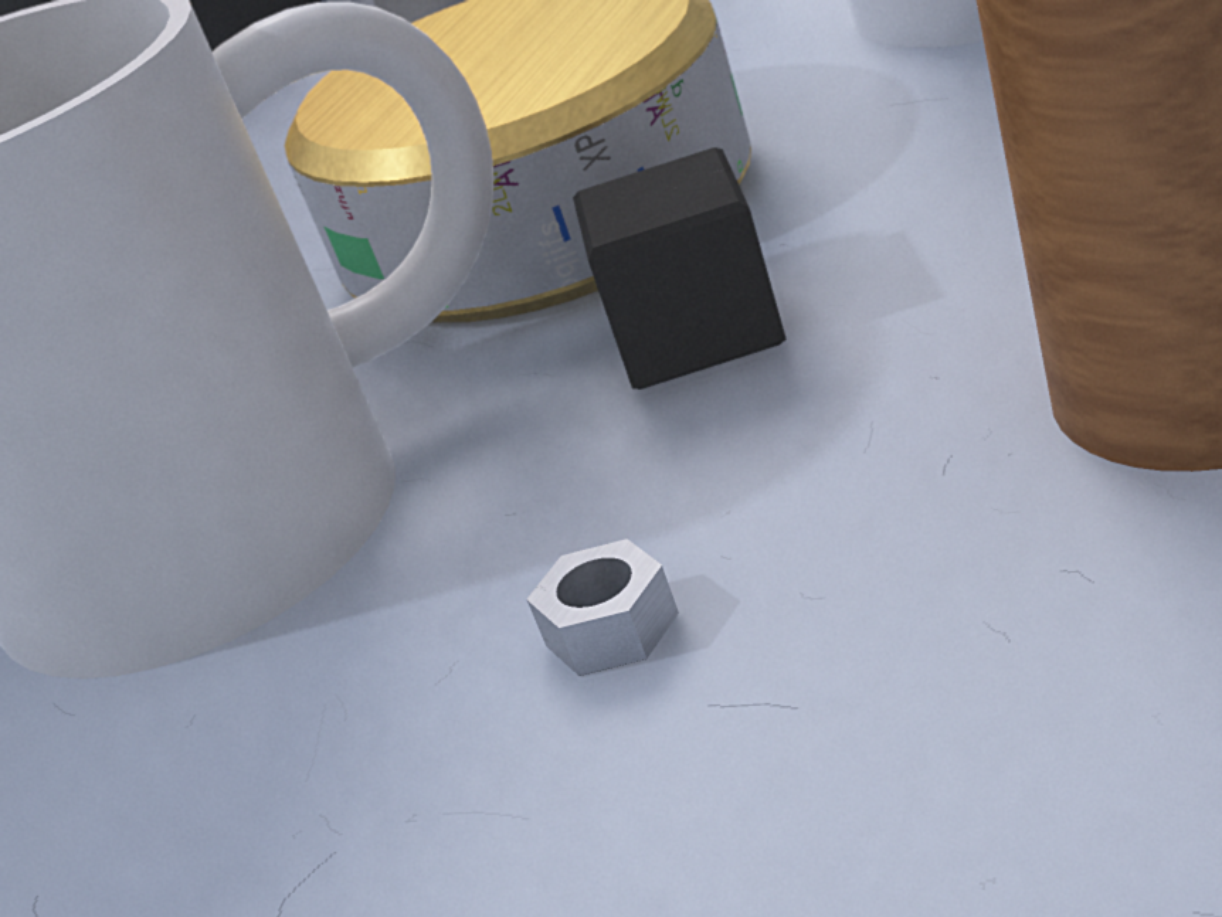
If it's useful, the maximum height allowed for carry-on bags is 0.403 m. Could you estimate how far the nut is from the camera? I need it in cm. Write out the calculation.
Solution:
Actual size ≈ 1.8 cm
Edges: (537, 624), (669, 591)
Size in pixels = √((669 − 537)² + (624 − 591)²) = 136 px
Focal length ≈ 1770 px
Distance = focal length × actual size ÷ size in pixels = 1770 × 1.8 ÷ 136 = 23.4 cm
